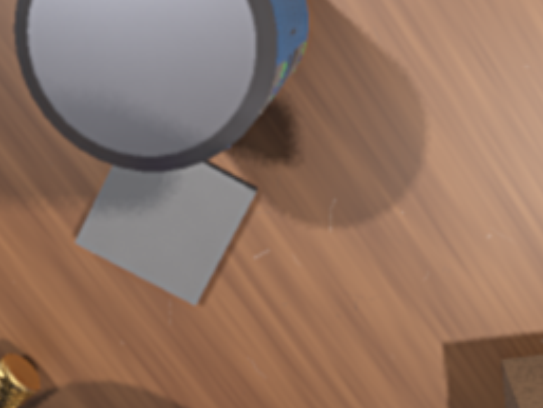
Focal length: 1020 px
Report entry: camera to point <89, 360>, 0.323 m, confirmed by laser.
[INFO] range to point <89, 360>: 0.323 m
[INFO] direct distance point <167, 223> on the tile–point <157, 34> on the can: 0.128 m
